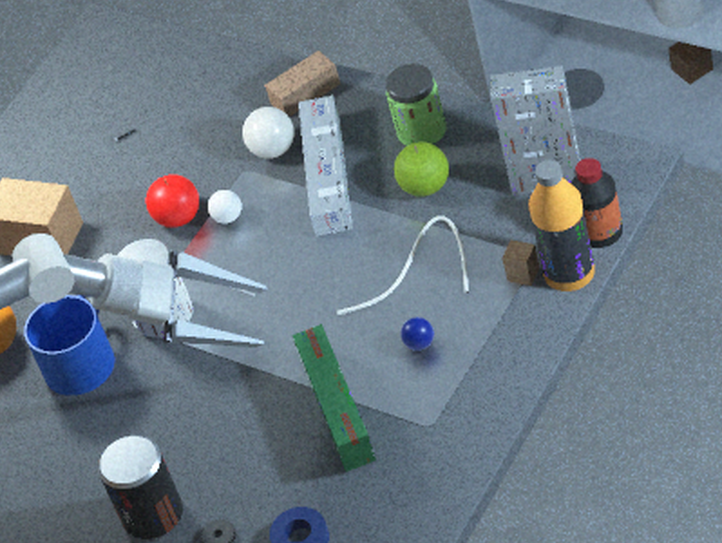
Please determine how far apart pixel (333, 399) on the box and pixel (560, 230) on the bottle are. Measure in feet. Close to 1.1 feet.
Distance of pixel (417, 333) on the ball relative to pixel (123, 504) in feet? I get 1.3 feet.
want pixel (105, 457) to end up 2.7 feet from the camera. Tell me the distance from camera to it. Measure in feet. 9.2 feet or so.
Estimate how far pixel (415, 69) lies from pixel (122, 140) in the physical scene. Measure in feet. ~1.4 feet
